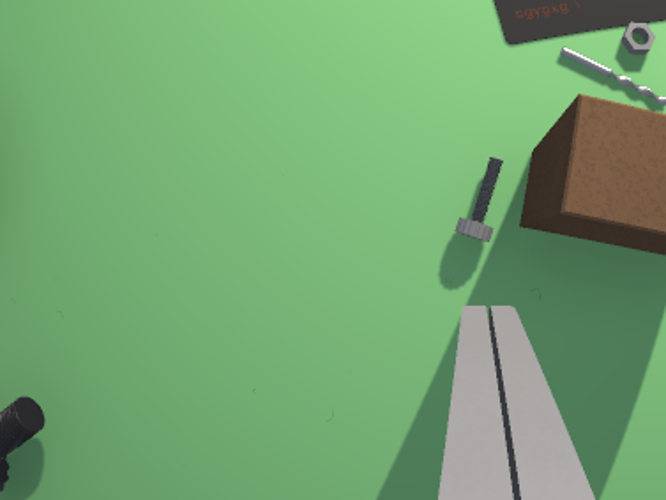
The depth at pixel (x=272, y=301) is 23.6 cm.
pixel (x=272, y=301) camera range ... 23.6 cm
